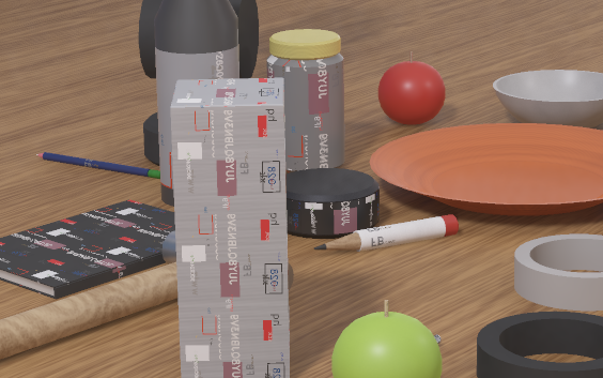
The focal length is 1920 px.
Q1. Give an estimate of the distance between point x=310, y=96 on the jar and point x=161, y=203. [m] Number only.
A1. 0.159

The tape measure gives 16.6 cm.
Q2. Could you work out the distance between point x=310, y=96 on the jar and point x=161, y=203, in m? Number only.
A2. 0.166

